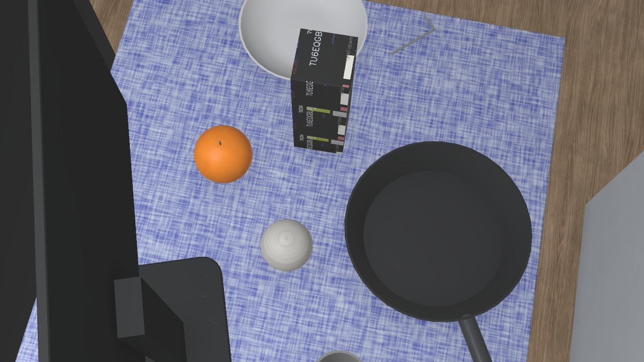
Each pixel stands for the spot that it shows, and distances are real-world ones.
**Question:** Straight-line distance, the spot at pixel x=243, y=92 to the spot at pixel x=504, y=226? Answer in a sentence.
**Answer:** Measured in 3D, the distance from the spot at pixel x=243, y=92 to the spot at pixel x=504, y=226 is 0.404 m.

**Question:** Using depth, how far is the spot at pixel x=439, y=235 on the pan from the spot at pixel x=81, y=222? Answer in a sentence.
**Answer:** In the real scene, the spot at pixel x=439, y=235 on the pan and the spot at pixel x=81, y=222 are separated by 0.533 m, point to point.

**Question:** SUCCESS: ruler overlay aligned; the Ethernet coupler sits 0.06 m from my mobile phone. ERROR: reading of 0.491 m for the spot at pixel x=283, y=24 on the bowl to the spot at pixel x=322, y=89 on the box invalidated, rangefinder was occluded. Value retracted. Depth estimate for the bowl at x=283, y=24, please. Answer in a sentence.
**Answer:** The range from the camera to the bowl at x=283, y=24 is 1.161 m.

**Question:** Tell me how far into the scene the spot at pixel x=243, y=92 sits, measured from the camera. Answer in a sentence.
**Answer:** The camera is separated from the spot at pixel x=243, y=92 by 1.129 m.

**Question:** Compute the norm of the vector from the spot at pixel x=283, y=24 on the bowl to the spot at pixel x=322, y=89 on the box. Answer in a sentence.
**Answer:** The vector from the spot at pixel x=283, y=24 on the bowl to the spot at pixel x=322, y=89 on the box has a length of 0.278 m.

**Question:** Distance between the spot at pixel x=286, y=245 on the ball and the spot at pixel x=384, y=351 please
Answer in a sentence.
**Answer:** A string stretched from the spot at pixel x=286, y=245 on the ball to the spot at pixel x=384, y=351 would measure 0.185 m.

